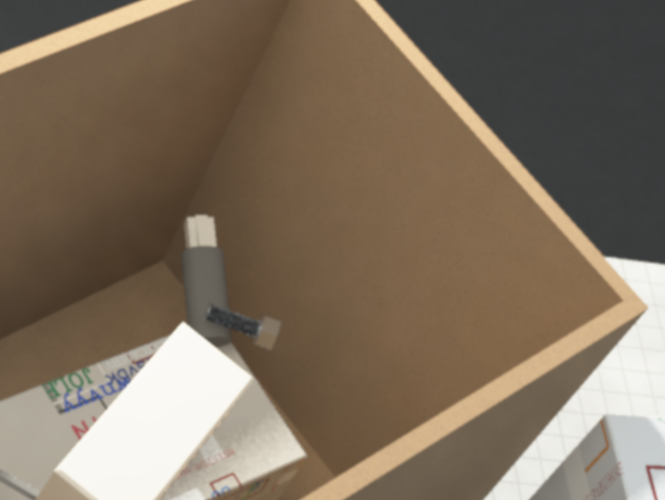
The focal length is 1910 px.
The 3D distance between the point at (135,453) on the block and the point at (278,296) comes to 215 mm.
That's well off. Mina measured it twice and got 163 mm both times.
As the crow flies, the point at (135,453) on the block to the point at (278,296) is 163 mm.
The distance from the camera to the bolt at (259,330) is 608 mm.
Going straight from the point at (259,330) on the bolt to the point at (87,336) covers 85 mm.
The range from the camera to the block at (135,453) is 497 mm.
